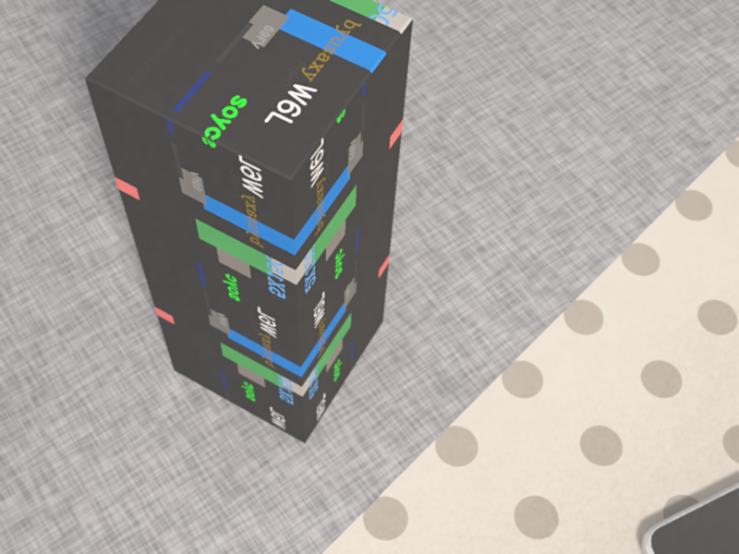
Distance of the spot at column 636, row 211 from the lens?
53 centimetres

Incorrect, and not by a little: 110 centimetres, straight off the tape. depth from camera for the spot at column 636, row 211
110 centimetres

